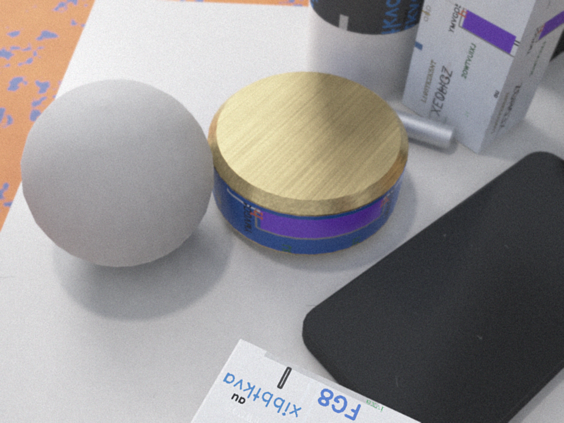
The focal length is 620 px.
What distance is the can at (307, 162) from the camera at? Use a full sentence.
The can at (307, 162) sits 24.8 centimetres from the camera.
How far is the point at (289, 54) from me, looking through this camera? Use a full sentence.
The depth of the point at (289, 54) is 34.9 centimetres.
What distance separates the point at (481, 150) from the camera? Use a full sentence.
The distance from the camera to the point at (481, 150) is 30.2 centimetres.
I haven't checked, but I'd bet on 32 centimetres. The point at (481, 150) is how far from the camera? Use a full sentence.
Seen from the camera, the point at (481, 150) lies at a depth of 30.2 centimetres.
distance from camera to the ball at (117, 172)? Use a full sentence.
The depth of the ball at (117, 172) is 20.6 centimetres.
